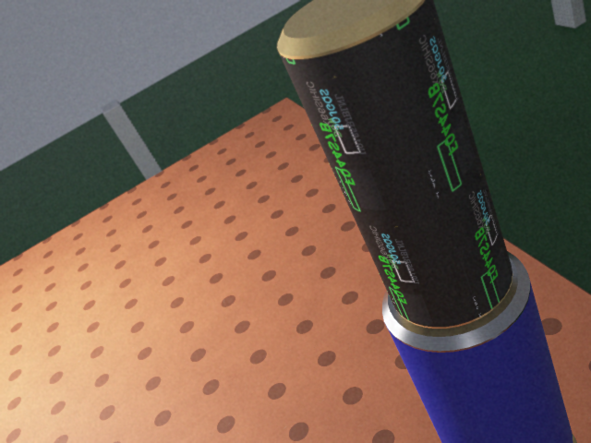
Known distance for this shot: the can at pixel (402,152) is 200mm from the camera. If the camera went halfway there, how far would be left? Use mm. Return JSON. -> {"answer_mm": 100}
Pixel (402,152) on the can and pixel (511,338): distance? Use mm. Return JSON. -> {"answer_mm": 98}
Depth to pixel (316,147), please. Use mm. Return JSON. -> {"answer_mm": 951}
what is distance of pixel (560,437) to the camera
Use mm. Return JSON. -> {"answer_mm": 294}
